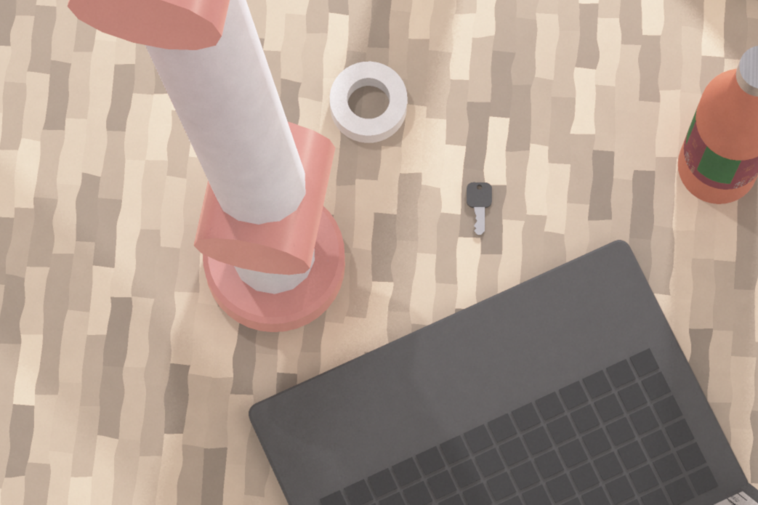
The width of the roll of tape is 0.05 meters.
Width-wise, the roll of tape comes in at 0.05 meters.
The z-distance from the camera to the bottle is 1.6 meters.
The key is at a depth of 1.73 meters.
